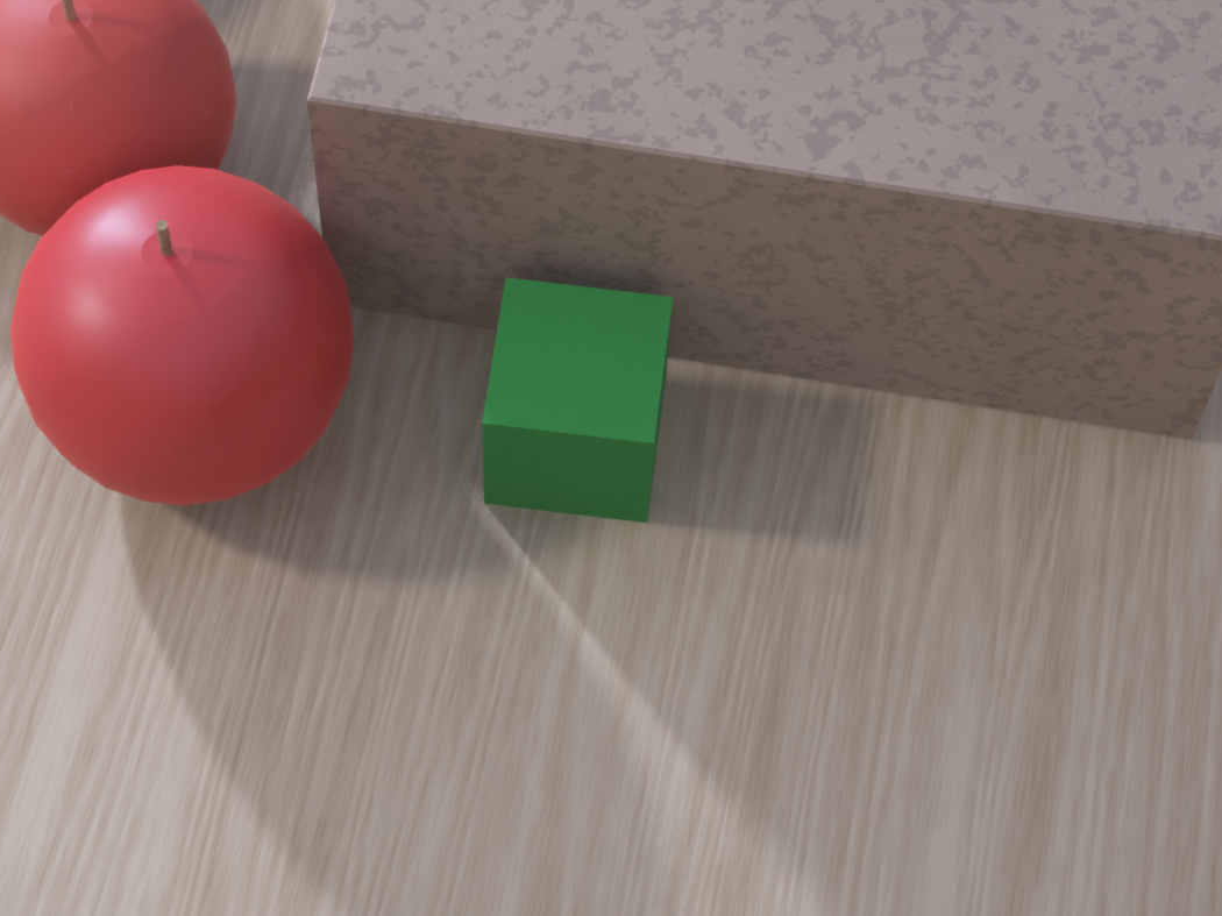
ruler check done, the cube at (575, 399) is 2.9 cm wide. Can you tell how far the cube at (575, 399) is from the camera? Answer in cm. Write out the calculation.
Physical span = 2.9 cm (given)
Edge pixels: (488, 389), (661, 410)
Apparent span = √((661 − 488)² + (410 − 389)²) = 174 px
Focal length ≈ 2900 px
Distance = focal length × physical span / apparent span = 2900 × 2.9 / 174 = 48.3 cm
